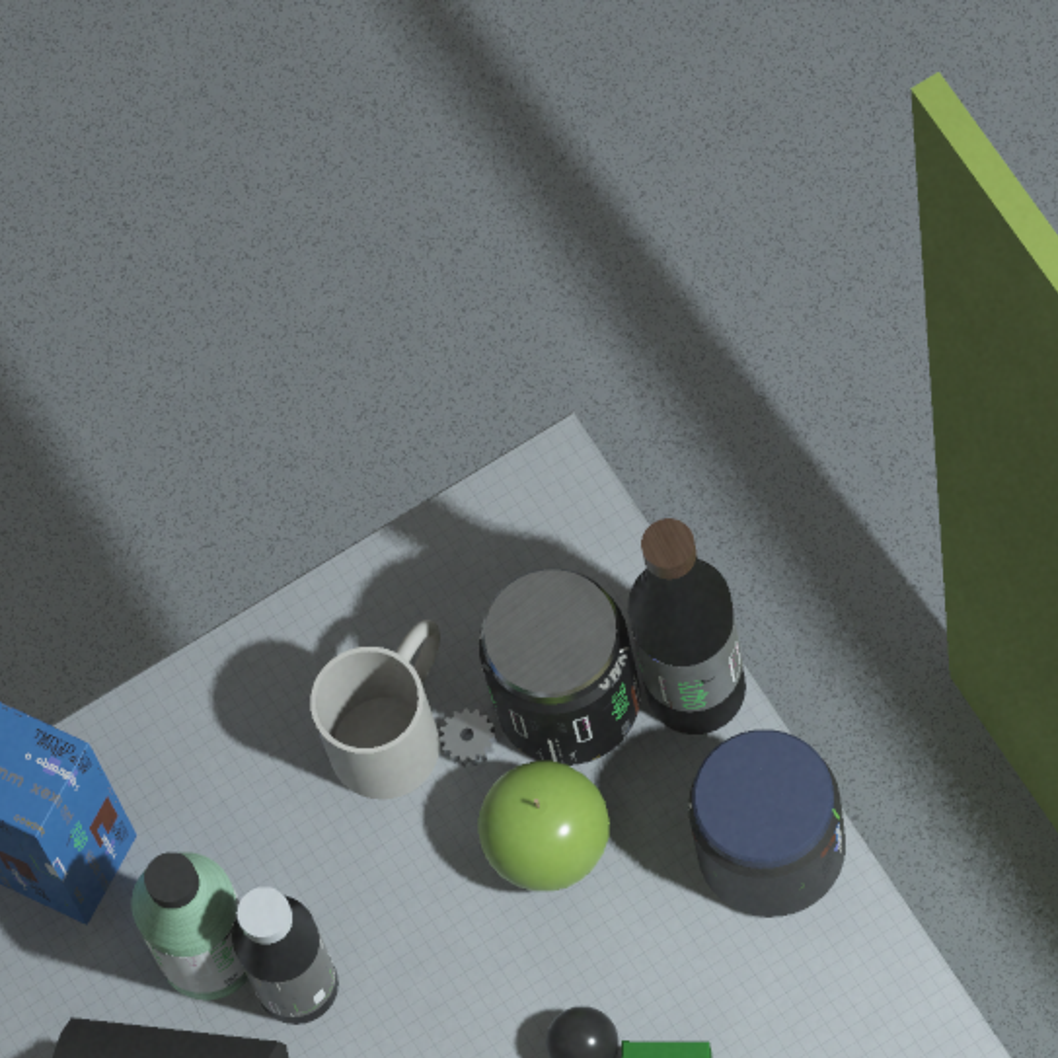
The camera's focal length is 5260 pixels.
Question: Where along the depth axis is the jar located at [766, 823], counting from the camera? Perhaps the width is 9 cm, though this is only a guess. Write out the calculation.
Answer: Real size ≈ 8.5 cm
Opposite edges: (695, 837), (840, 808)
Apparent size = sqrt((840 - 695)^2 + (837 - 808)^2) = 148 px
Distance from the camera = focal length * real size / apparent size = 5260 * 8.5 / 148 = 302.1 cm
